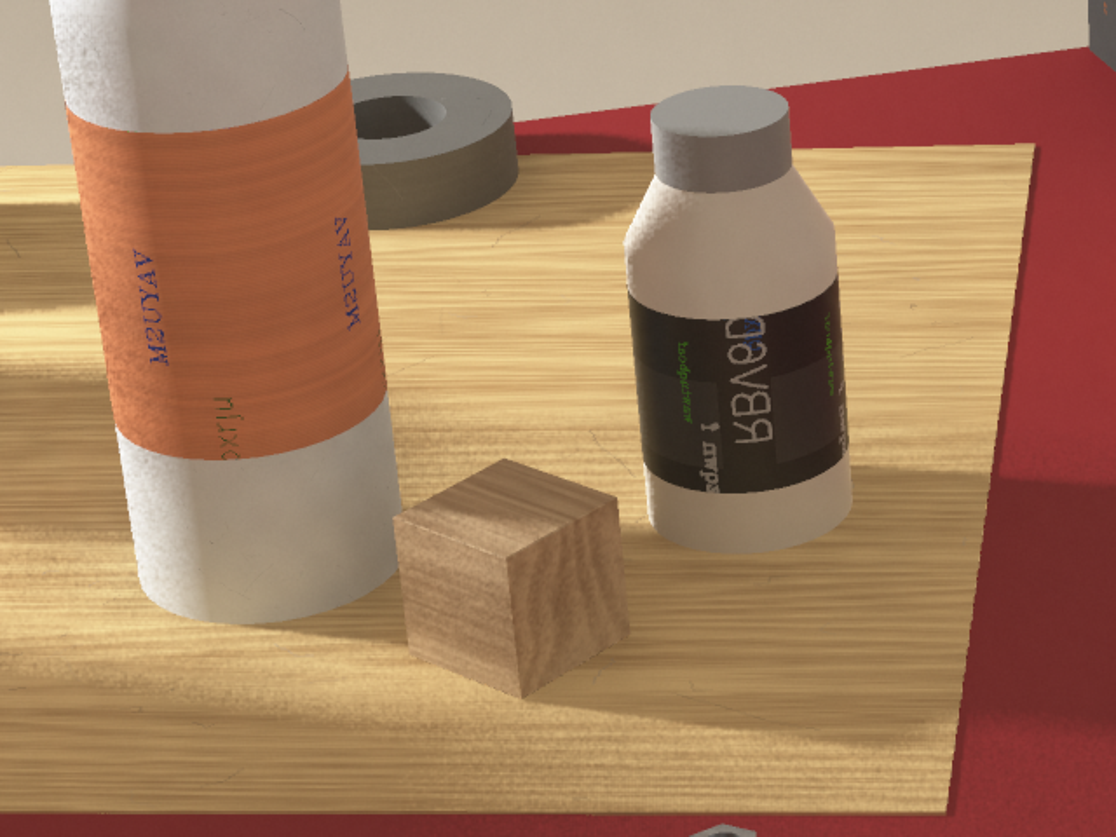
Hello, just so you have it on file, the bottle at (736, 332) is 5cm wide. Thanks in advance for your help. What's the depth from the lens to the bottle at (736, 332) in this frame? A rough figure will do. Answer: 93cm.
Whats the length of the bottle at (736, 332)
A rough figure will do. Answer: 11cm.
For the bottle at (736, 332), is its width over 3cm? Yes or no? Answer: Yes.
